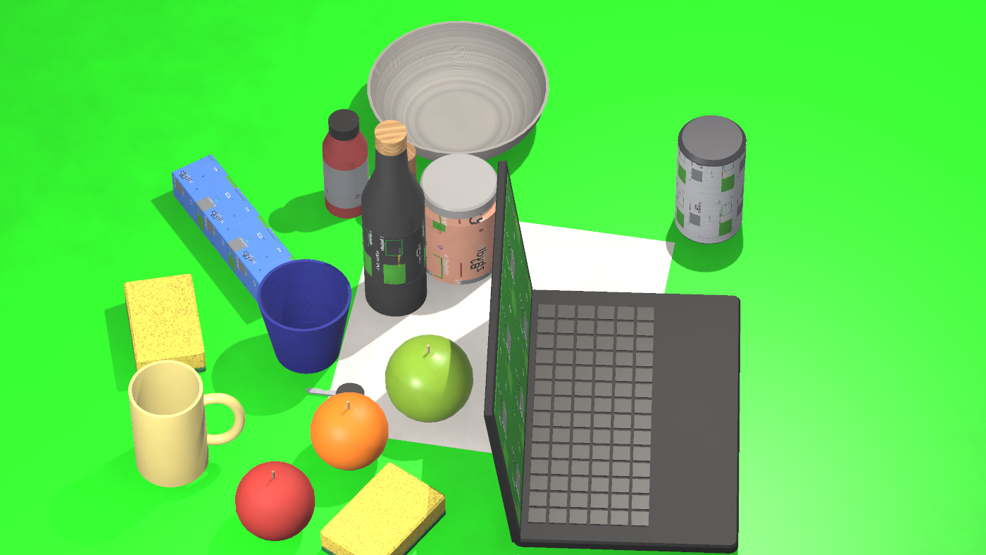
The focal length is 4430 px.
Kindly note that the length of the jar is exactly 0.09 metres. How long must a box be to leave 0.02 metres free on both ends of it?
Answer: Going by the figure you gave, it's 0.13 metres.
